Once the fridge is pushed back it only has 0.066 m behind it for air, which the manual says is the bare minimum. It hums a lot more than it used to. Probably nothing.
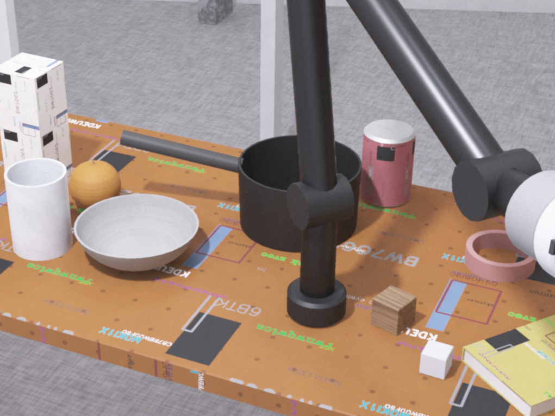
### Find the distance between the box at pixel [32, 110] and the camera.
1.5 m

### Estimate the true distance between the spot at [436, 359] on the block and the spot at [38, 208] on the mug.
0.5 m

